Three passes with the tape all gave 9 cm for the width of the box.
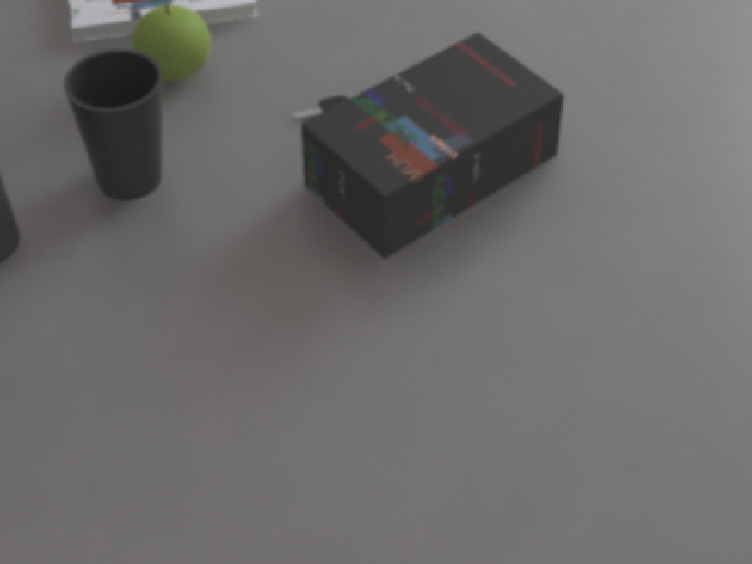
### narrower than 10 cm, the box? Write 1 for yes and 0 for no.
1

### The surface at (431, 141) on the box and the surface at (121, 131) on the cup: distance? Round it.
17 cm

